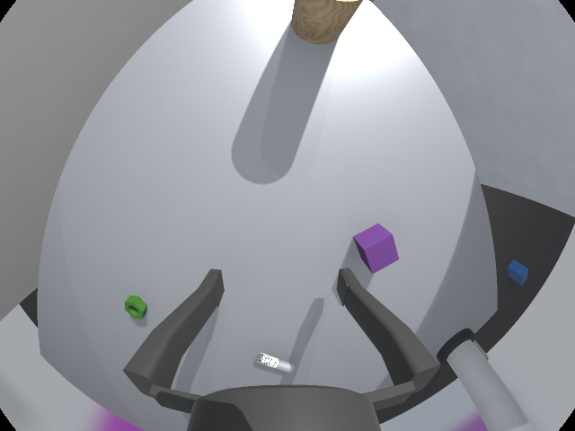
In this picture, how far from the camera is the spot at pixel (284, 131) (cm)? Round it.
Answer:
16 cm
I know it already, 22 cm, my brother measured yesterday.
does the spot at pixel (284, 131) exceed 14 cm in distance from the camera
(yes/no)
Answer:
Yes
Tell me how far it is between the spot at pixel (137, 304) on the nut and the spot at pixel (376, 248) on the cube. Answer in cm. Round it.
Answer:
35 cm
